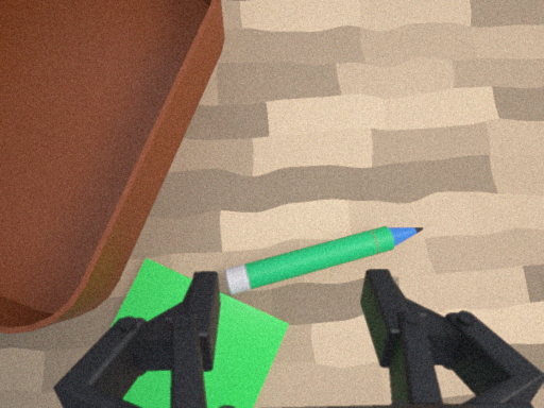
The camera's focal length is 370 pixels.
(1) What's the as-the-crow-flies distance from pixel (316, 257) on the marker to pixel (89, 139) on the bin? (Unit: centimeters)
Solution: My estimate is 17.8cm.
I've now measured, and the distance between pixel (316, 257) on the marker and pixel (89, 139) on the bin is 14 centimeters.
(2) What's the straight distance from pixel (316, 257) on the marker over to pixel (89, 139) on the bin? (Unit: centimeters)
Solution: Straight line: 14cm.
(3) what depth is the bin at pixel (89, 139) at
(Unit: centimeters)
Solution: That's 20.5cm.
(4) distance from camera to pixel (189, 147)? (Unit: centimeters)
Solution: Depth: 21.1cm.
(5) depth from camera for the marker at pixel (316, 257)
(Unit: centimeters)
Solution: 19.2cm from the camera.
